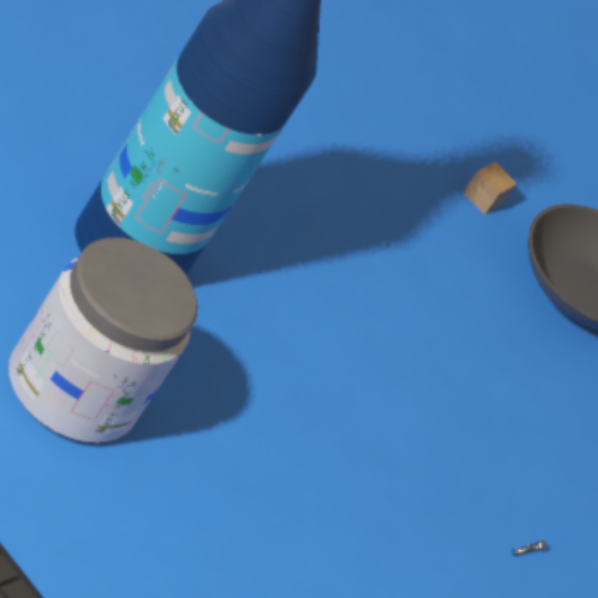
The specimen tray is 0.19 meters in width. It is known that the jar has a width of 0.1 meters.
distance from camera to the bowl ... 3.65 meters
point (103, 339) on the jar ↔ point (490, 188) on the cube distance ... 0.54 meters
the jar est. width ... 0.1 meters
